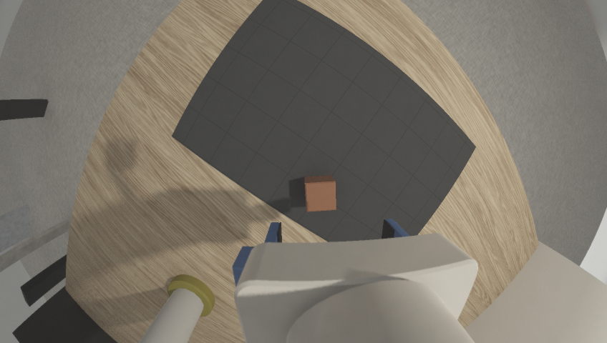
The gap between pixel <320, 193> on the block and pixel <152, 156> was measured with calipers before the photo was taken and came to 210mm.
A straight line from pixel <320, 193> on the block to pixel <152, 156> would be 210mm long.
